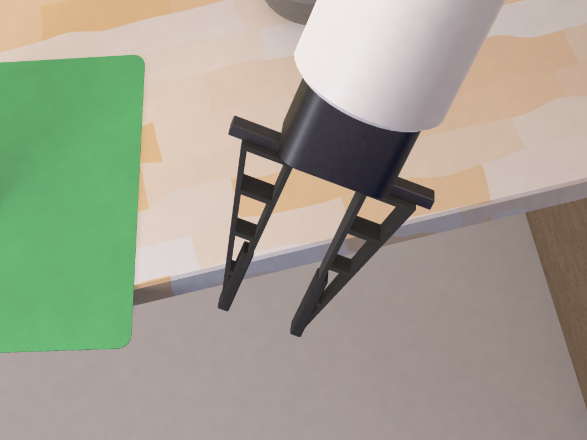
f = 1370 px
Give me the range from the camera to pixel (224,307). About 27 in.
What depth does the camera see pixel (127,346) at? About 70.5 in.
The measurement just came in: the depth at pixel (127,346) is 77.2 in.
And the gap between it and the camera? 77.2 in.
